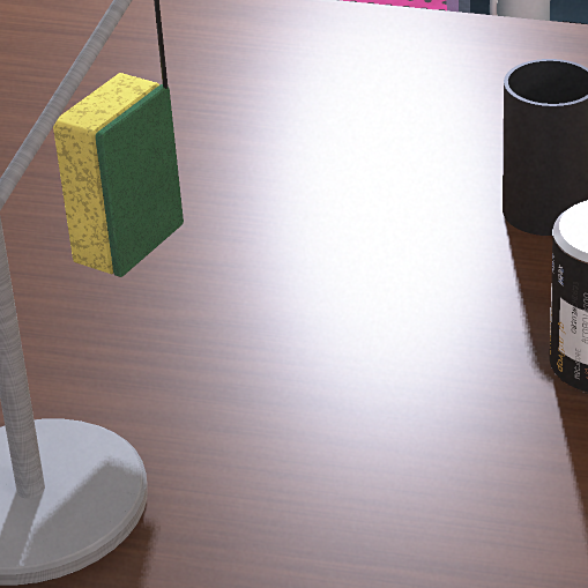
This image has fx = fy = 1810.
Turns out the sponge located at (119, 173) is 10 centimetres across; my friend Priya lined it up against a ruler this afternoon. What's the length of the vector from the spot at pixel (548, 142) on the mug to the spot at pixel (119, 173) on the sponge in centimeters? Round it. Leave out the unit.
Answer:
44
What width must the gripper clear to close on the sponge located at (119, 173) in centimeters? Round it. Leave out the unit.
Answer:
10
